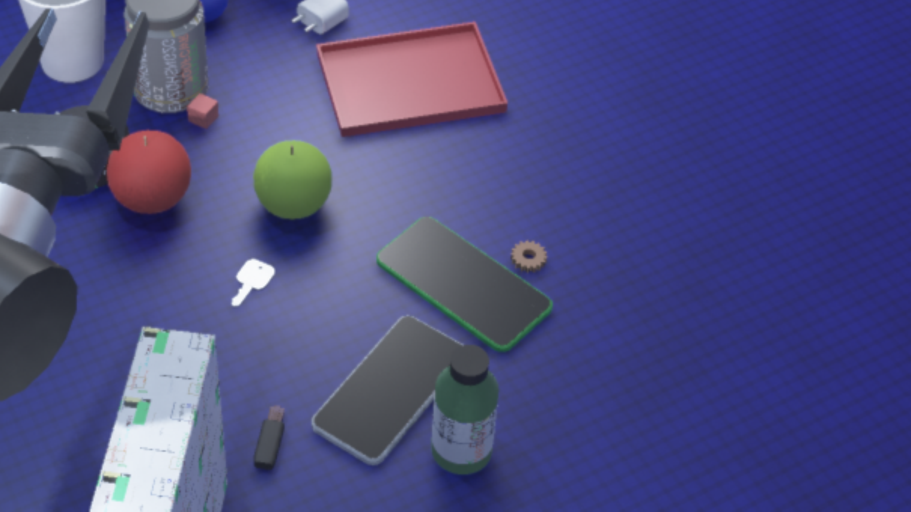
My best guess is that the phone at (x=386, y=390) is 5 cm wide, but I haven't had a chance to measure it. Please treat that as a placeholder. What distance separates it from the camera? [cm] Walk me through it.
Real span ≈ 6.7 cm
Opposite edges: (360, 364), (419, 413)
Span in the image = √((419 − 360)² + (413 − 364)²) = 77 px
Focal length ≈ 1690 px
Distance from the camera = focal length × real span / span in the image = 1690 × 6.7 / 77 = 147.1 cm
